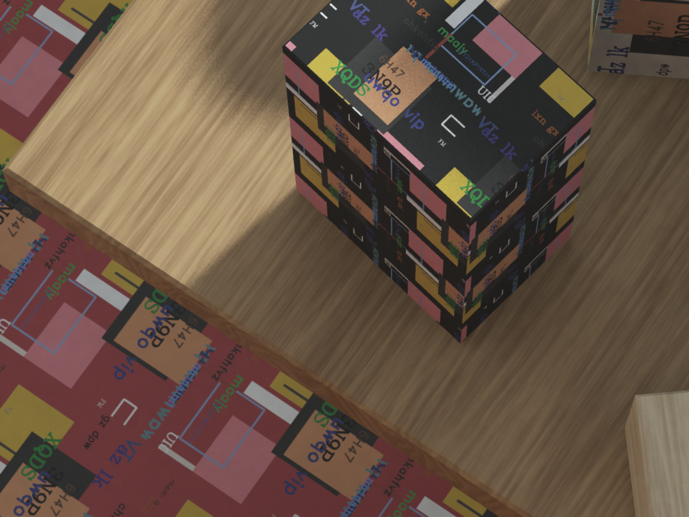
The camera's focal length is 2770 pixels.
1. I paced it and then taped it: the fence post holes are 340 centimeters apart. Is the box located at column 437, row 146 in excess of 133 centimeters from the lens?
No
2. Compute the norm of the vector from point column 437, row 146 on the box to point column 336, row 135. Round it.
Close to 6 centimeters.
